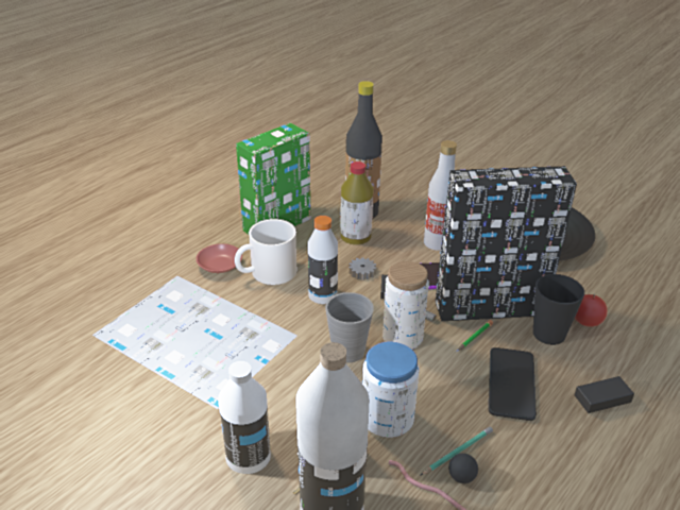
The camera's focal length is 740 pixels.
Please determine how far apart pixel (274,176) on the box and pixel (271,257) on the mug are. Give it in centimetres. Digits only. 18.5
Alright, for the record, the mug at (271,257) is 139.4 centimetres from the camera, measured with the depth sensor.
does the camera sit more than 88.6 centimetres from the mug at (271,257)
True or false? true
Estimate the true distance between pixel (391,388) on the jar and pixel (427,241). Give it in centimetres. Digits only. 52.9
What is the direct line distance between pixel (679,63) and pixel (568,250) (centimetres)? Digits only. 121.7
